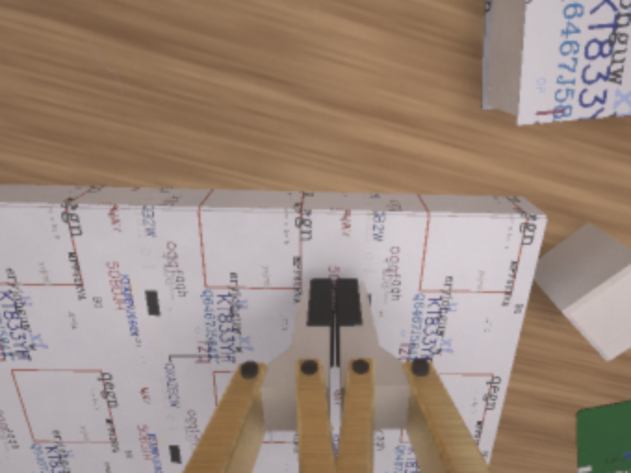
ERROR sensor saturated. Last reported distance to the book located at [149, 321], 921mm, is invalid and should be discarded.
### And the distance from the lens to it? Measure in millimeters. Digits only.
159

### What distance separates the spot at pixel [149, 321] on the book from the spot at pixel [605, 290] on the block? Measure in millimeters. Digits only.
163

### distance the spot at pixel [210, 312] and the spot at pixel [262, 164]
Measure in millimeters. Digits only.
59

